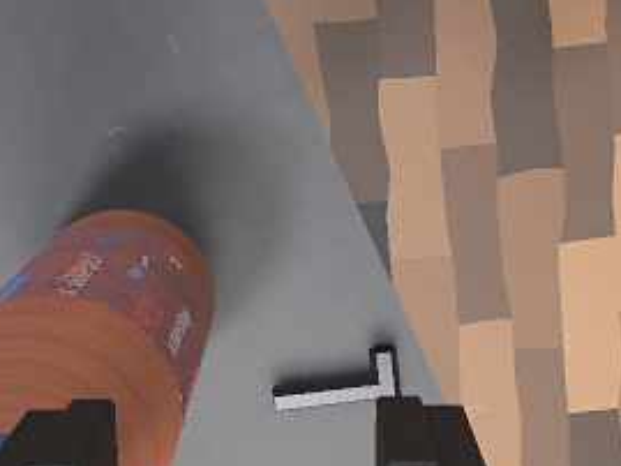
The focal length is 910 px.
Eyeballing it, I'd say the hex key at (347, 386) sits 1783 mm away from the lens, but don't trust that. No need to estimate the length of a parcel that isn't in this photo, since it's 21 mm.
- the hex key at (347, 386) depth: 269 mm
